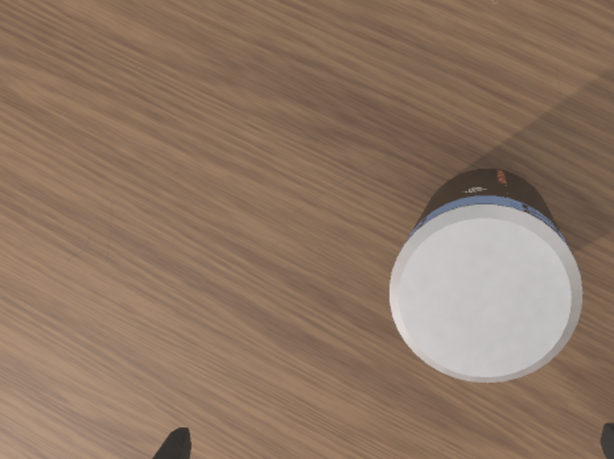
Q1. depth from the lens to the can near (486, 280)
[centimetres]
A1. 21.1

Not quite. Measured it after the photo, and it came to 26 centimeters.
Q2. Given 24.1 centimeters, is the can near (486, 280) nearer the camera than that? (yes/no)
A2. no

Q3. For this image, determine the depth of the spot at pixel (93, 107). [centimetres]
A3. 46.4

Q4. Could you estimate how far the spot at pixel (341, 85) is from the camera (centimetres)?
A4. 41.1

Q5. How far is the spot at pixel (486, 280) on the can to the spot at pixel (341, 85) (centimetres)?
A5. 19.7

